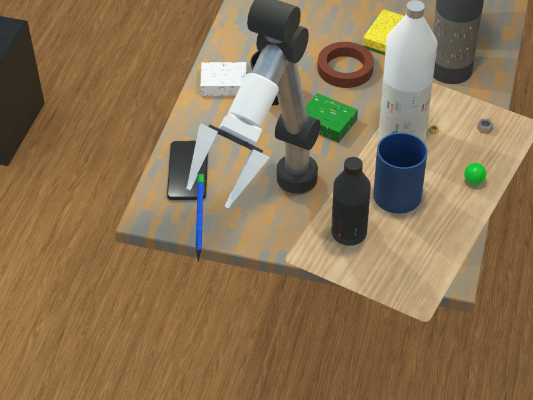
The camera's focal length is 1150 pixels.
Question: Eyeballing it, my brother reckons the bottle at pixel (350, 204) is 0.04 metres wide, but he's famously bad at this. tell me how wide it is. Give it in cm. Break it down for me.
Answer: Depth ≈ 190.7 cm
Endpoints: (333, 200), (369, 202)
Apparent size = √((369 − 333)² + (202 − 200)²) = 36 px
True size = depth × apparent size / focal length = 190.7 × 36 / 1150 = 6.0 cm
